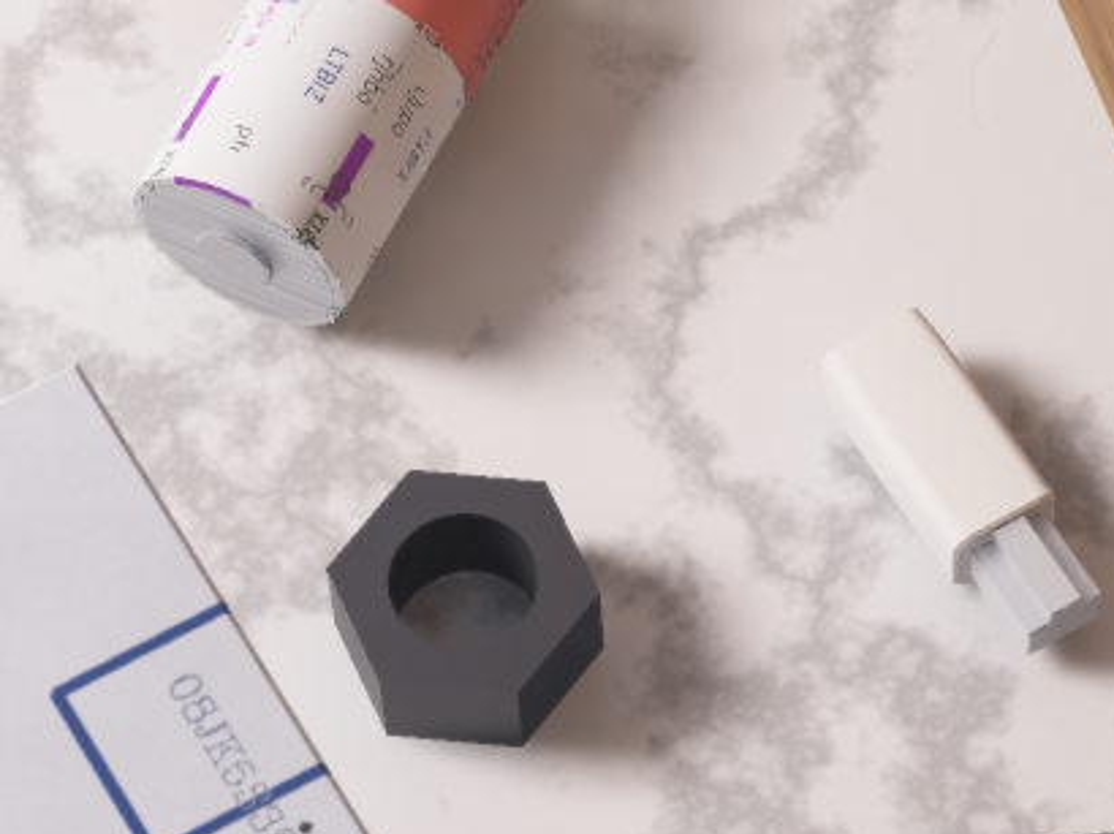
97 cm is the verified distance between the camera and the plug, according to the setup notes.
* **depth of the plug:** 97 cm
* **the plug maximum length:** 6 cm
